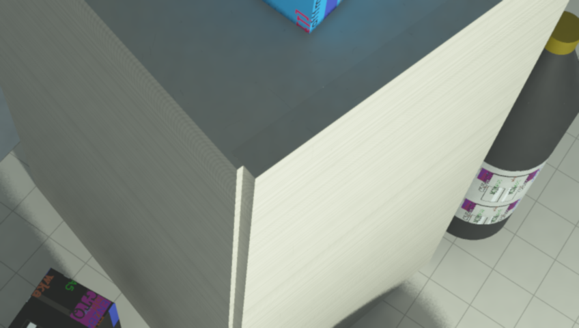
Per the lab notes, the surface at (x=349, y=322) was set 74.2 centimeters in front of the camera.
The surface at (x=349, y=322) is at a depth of 74.2 centimeters.
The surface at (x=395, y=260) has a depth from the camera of 68.1 centimeters.
